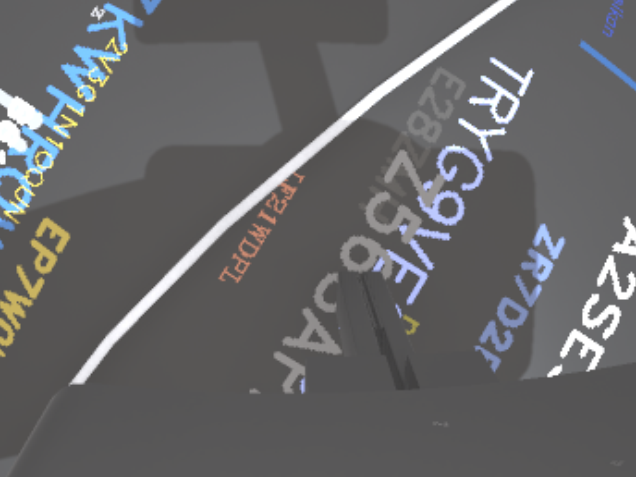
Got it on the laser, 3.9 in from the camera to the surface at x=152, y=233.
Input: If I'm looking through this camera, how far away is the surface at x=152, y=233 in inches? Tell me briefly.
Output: Based on your figure, 3.9 in.
